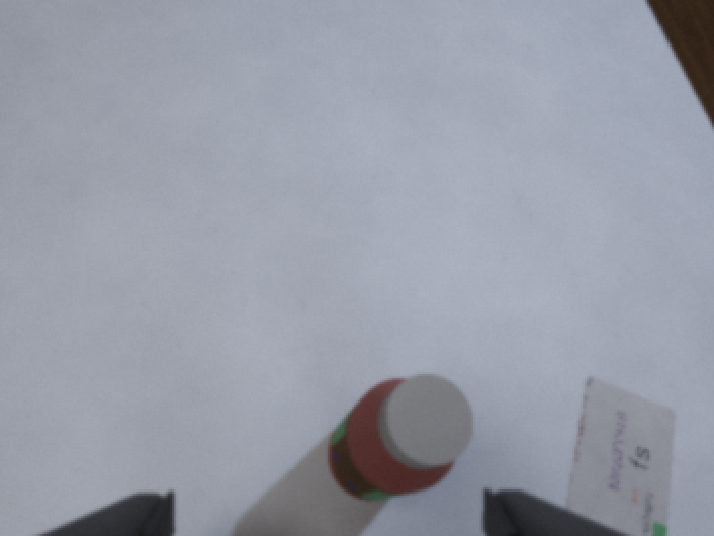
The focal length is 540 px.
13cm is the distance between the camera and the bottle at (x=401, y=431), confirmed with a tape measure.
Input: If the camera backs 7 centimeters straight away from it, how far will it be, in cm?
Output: 20
